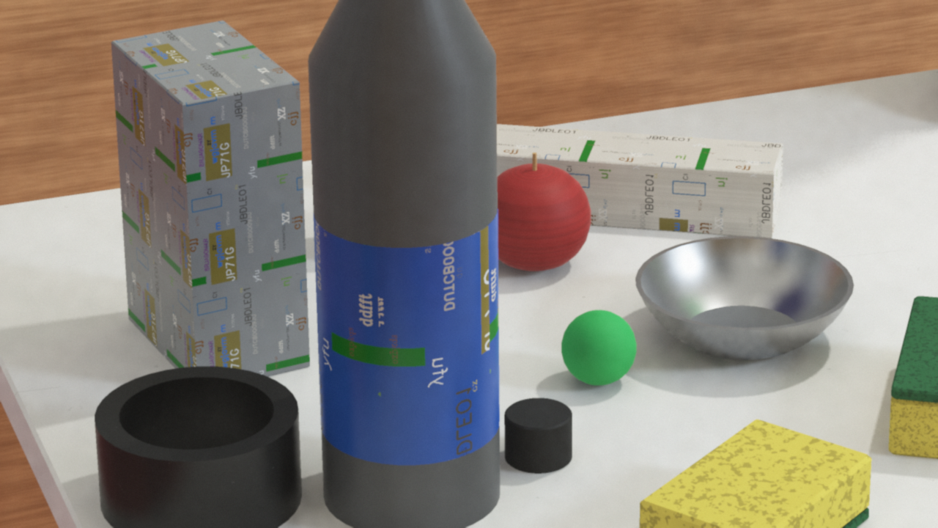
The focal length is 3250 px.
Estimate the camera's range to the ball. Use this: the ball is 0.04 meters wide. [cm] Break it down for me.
Actual span: about 4.0 cm (given)
Edges: (572, 374), (625, 321)
Span in the image = sqrt((625 - 572)^2 + (374 - 321)^2) = 75 px
Distance from the camera = focal length * actual span / span in the image = 3250 * 4.0 / 75 = 173.3 cm
